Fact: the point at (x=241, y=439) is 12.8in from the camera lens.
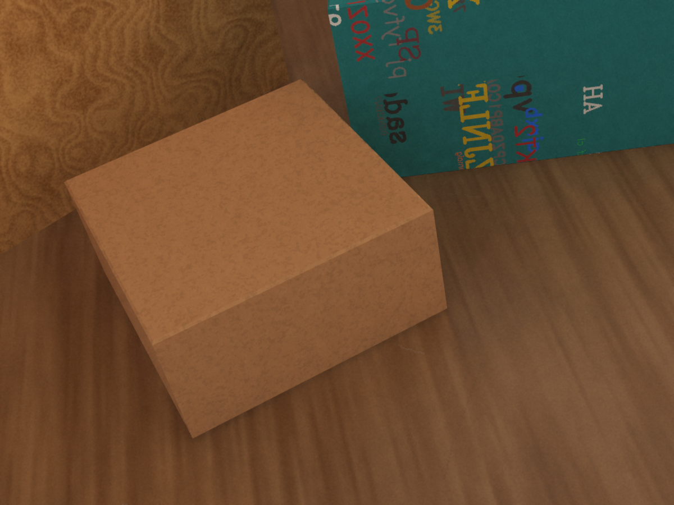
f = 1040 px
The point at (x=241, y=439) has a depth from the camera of 12.8in.
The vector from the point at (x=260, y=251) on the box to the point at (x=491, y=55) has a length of 4.5in.
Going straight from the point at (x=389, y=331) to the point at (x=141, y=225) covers 3.5in.
